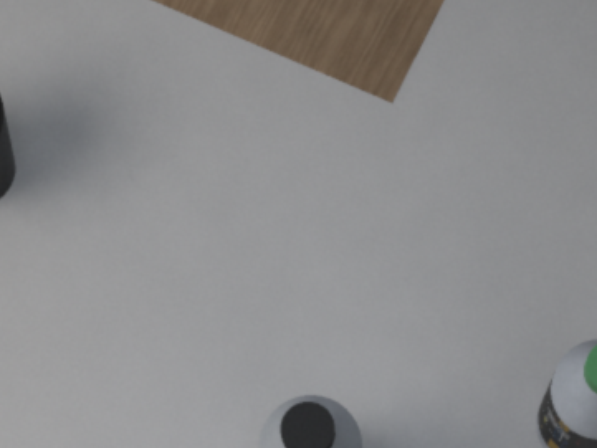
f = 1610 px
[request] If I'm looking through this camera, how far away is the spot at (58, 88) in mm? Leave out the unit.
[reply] 1135
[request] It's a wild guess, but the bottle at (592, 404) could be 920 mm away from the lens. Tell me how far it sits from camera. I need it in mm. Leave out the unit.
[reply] 916
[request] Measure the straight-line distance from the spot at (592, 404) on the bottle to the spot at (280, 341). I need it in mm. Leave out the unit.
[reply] 236
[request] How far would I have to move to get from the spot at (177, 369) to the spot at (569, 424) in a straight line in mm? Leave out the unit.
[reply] 268
